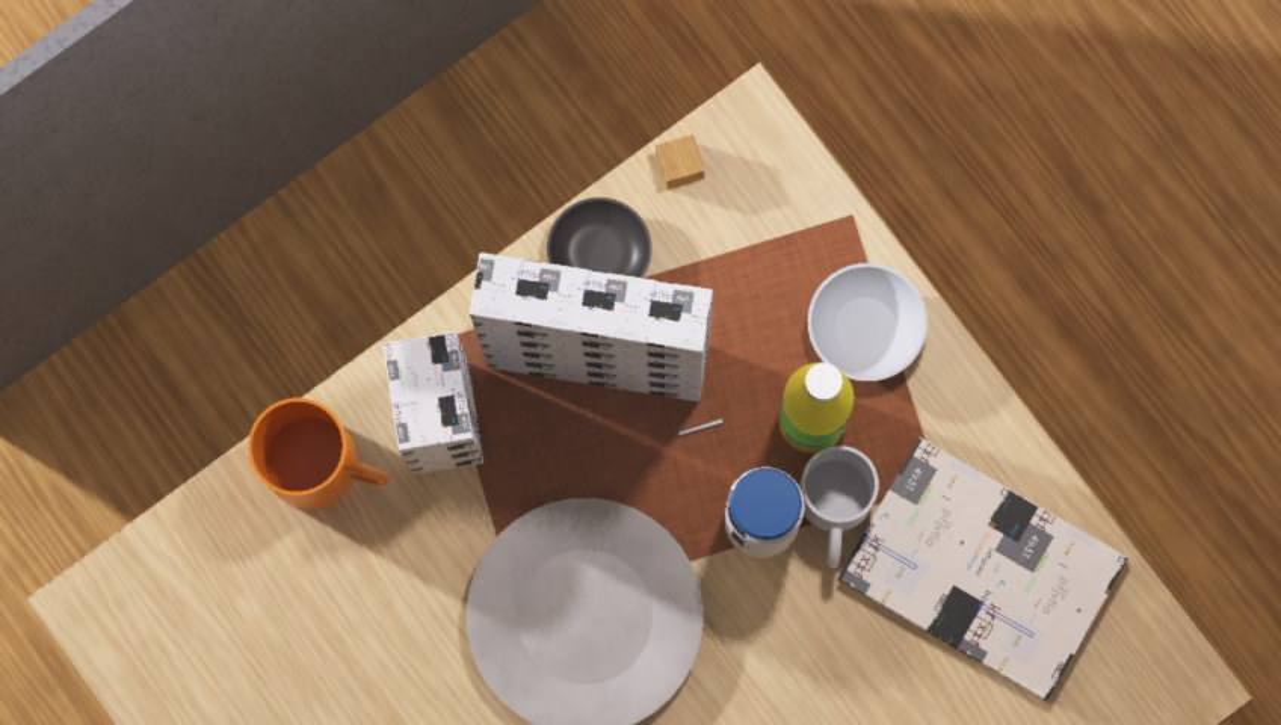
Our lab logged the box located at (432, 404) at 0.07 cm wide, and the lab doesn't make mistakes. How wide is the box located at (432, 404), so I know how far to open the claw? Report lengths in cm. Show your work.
0.07 cm can't be right, so I'll go by the picture.
Distance ≈ 277.7 cm
Edge pixels: (394, 409), (471, 397)
Size in pixels = √((471 − 394)² + (409 − 397)²) = 78 px
Focal length ≈ 3280 px
Real size = distance × size in pixels ÷ focal length = 277.7 × 78 ÷ 3280 = 6.6 cm
